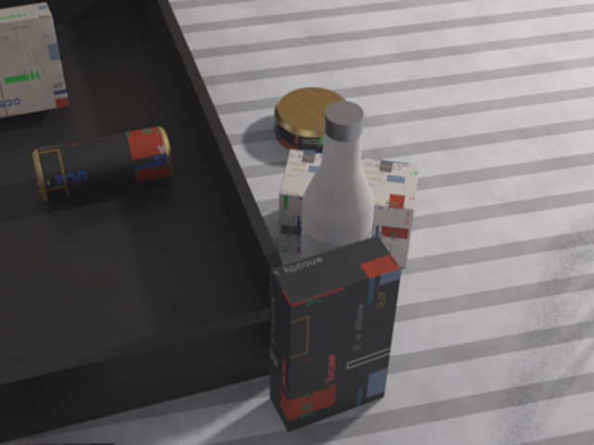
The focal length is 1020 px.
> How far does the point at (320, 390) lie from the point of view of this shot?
32.6 inches.
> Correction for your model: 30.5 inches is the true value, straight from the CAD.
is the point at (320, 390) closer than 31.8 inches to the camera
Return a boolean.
True
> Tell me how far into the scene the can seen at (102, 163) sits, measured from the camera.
37.4 inches.
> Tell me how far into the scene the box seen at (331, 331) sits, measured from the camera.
28.7 inches.
